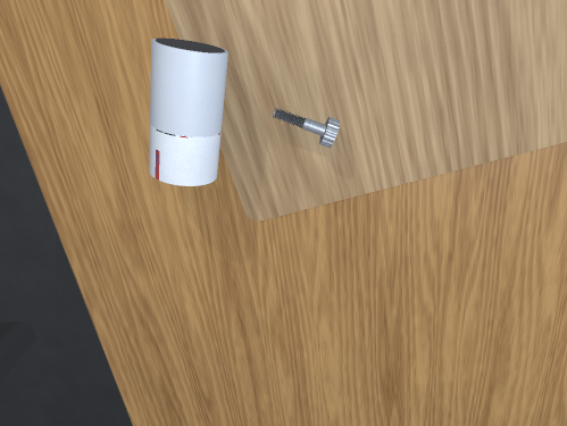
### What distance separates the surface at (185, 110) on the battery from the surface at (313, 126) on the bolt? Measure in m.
0.062

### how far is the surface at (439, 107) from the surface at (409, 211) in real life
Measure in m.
0.06

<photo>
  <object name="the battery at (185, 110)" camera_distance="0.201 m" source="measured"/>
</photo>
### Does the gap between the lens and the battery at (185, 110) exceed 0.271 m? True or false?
false

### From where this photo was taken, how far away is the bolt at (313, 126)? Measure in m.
0.224

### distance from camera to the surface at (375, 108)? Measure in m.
0.229

